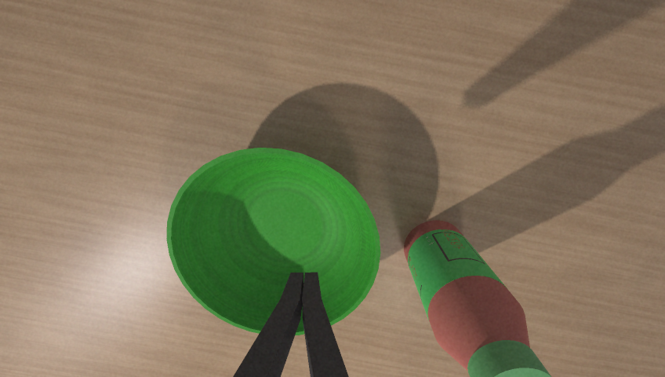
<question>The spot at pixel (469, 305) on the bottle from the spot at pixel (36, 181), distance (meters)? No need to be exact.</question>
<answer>~0.31 m</answer>
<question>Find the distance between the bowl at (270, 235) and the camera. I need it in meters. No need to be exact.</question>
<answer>I'd say 0.22 m.</answer>
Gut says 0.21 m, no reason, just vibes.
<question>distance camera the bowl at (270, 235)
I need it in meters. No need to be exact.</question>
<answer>Estimated at 0.22 m.</answer>
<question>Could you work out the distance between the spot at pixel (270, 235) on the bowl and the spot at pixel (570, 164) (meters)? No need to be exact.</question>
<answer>approx 0.22 m</answer>
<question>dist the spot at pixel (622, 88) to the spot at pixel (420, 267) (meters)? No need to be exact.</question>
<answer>Roughly 0.17 m.</answer>
